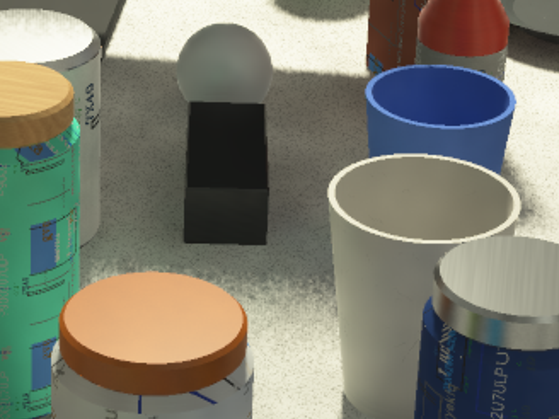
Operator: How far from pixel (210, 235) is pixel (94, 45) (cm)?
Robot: 11.9 cm
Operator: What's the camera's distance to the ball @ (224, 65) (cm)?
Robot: 126.9 cm
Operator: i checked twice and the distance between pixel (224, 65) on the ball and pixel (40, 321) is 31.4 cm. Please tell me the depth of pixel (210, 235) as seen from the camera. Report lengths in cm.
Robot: 116.9 cm
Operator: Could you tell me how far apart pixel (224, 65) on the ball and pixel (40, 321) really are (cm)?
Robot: 31.4 cm
